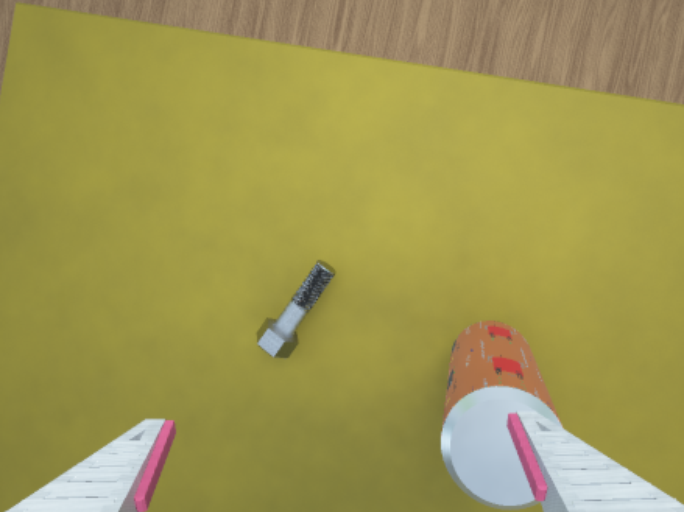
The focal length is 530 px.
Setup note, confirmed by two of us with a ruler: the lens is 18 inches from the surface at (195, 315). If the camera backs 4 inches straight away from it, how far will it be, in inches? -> 22
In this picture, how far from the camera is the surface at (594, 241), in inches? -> 14.8
